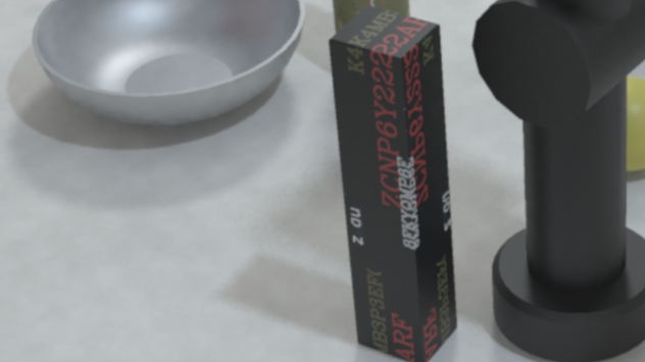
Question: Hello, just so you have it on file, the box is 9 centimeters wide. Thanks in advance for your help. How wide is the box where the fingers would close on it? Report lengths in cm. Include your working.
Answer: Physical size ≈ 9.0 cm (given)
No estimate is needed, so the answer is 9.0 cm.
